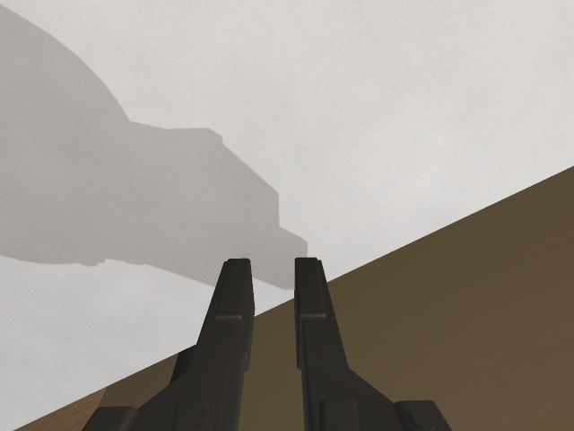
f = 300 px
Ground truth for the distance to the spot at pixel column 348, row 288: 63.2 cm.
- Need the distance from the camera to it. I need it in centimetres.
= 63.2
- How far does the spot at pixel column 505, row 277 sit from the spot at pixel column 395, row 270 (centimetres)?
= 17.9
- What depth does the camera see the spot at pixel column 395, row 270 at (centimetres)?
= 59.6
